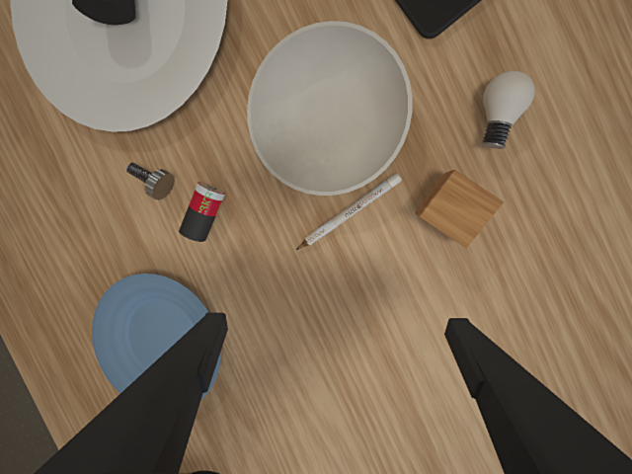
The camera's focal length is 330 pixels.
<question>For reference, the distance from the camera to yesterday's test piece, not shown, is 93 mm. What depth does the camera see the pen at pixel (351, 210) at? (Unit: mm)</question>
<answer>289 mm</answer>
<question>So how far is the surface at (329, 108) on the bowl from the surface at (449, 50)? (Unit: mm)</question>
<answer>104 mm</answer>
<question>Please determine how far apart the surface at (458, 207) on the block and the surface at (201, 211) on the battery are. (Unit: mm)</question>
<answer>213 mm</answer>
